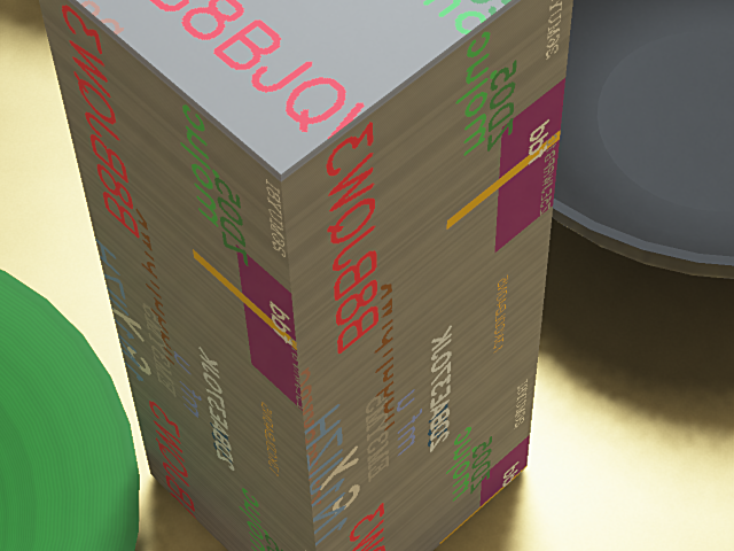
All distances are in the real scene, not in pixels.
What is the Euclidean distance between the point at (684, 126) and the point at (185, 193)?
0.264 m.
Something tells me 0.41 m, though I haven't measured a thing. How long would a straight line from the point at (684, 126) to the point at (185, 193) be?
0.264 m.
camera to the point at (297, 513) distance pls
0.47 m.
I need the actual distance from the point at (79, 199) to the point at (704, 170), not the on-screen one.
0.195 m.
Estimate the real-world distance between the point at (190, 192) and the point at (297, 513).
0.109 m.
